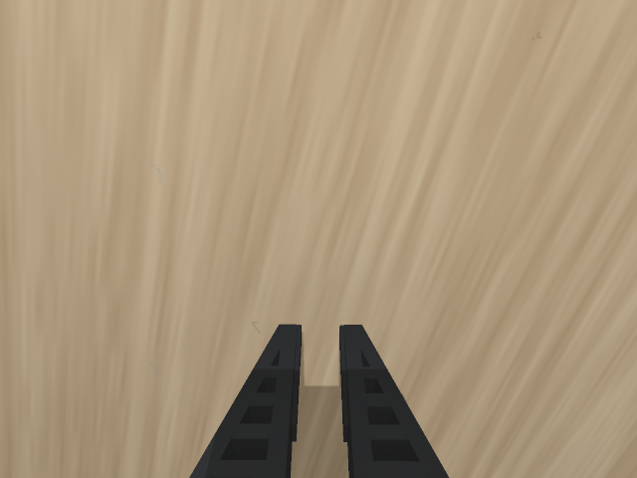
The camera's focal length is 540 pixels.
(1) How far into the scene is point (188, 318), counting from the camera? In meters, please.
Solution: 0.129
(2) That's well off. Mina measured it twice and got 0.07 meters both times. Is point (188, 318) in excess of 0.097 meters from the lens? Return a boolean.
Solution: False
